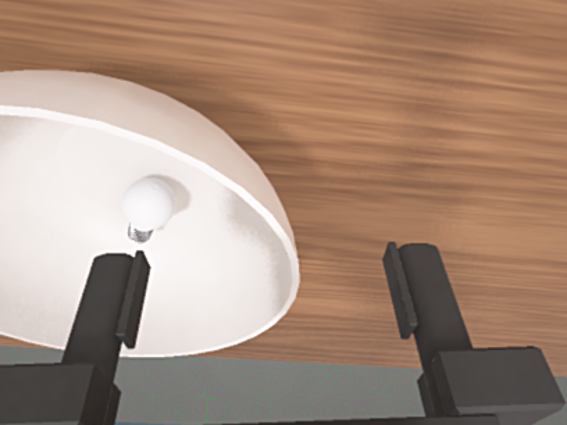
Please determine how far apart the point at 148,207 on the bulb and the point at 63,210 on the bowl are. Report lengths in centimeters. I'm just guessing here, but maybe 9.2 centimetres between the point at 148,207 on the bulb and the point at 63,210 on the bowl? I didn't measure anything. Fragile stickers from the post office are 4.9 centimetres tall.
Around 7 centimetres.
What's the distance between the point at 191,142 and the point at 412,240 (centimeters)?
Around 19.4 centimetres.
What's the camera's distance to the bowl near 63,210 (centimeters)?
Around 23.9 centimetres.
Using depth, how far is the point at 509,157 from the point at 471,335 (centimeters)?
Around 23.8 centimetres.
